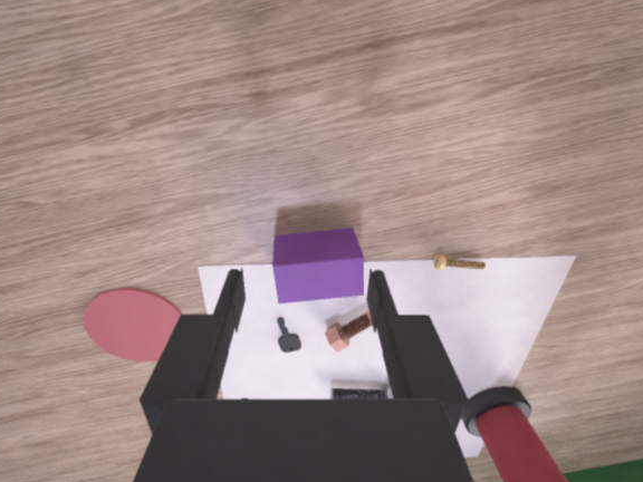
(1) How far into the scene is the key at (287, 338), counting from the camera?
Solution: Approximately 36.8 cm.
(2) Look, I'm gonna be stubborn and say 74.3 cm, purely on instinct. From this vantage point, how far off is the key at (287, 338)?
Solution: Approximately 36.8 cm.
